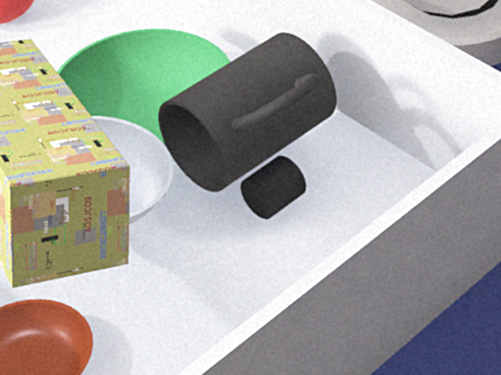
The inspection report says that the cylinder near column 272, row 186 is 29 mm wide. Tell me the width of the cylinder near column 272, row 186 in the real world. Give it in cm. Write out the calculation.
Actual span ≈ 2.9 cm, as given
No estimate is needed, so the answer is 2.9 cm.
